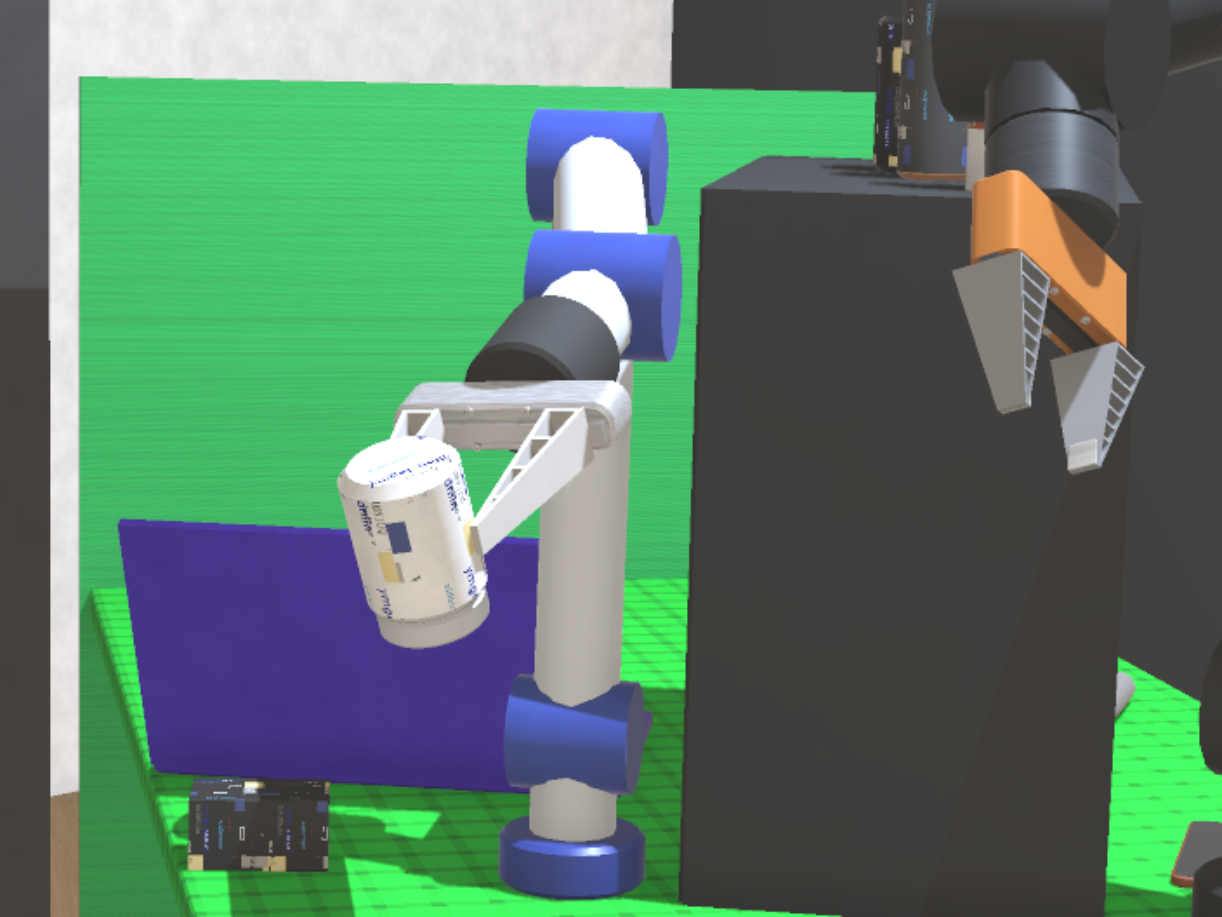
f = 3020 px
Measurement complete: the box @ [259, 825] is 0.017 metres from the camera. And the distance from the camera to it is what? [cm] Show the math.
0.017 metres can't be right, so I'll go by the picture.
Physical size: about 9.2 cm
Endpoints: (190, 824), (328, 824)
Size in the image = 328 - 190 = 138 px
Distance = focal length * physical size / size in the image = 3020 * 9.2 / 138 = 201.3 cm
